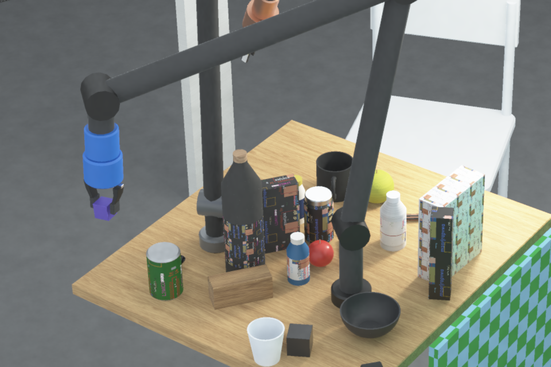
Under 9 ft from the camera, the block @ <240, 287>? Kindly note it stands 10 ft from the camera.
no
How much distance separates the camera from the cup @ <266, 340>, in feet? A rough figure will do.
about 9 ft
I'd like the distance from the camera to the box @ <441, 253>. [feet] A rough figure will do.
about 10 ft
